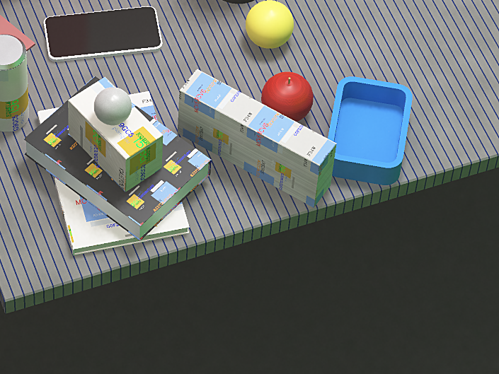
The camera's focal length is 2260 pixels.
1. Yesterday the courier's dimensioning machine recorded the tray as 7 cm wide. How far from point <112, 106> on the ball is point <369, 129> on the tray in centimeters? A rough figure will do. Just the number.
28
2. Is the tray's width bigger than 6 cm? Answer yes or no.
Yes.
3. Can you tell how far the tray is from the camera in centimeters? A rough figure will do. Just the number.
213
